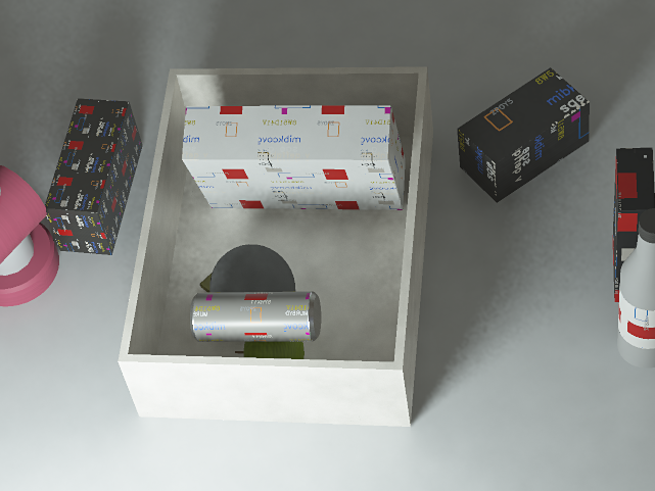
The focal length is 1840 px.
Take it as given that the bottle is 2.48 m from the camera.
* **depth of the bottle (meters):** 2.48
